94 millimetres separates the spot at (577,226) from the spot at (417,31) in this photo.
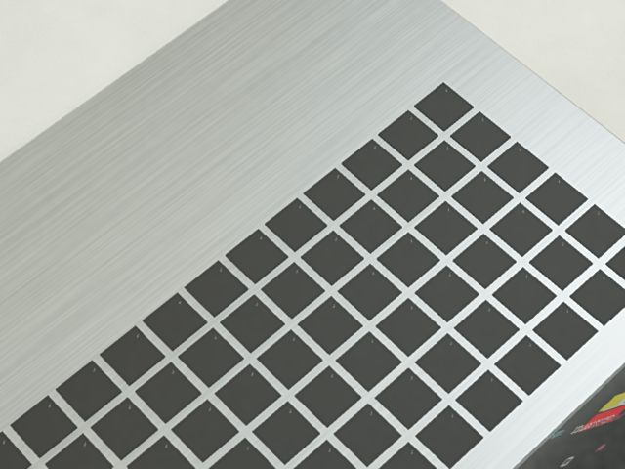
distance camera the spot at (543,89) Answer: Roughly 485 millimetres
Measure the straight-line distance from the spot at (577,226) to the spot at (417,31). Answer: 94 millimetres
